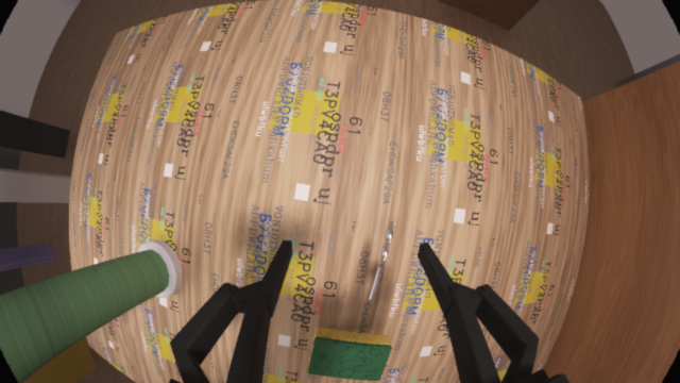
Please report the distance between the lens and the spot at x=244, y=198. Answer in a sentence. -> Measured from the camera, the spot at x=244, y=198 is 282 mm away.
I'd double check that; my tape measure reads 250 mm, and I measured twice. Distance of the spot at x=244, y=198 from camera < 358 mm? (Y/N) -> Y
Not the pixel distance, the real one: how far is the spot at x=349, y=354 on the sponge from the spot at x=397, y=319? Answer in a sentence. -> The spot at x=349, y=354 on the sponge and the spot at x=397, y=319 are 73 mm apart.
